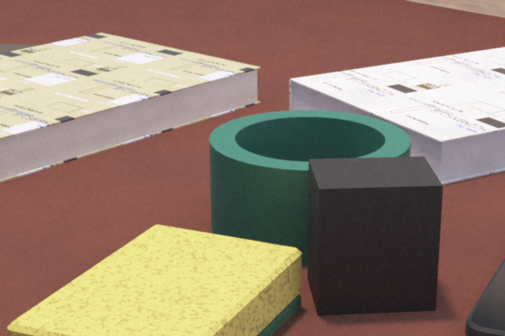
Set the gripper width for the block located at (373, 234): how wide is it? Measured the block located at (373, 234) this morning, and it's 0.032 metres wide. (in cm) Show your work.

True size = 3.2 cm (given)
There's nothing to calculate: the width is 3.2 cm.
